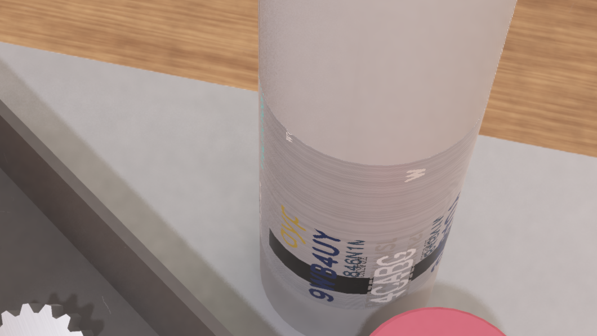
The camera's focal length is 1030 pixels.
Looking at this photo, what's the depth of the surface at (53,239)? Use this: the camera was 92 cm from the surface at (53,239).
92 cm
